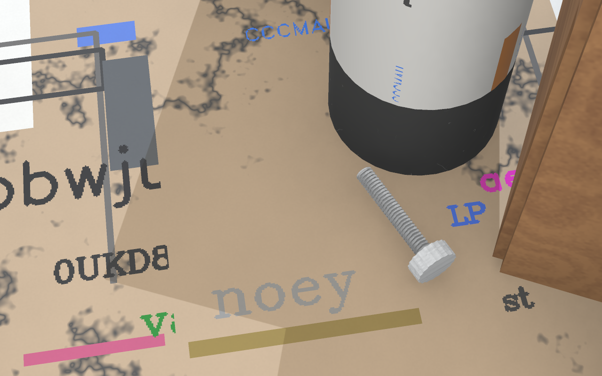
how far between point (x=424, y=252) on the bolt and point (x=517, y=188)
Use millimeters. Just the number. 40
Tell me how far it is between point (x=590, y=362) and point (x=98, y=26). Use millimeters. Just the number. 208
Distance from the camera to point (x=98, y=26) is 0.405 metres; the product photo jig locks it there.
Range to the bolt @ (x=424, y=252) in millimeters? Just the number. 340
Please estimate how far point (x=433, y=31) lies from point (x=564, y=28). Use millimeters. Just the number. 38
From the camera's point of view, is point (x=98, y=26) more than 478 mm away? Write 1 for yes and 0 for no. 0
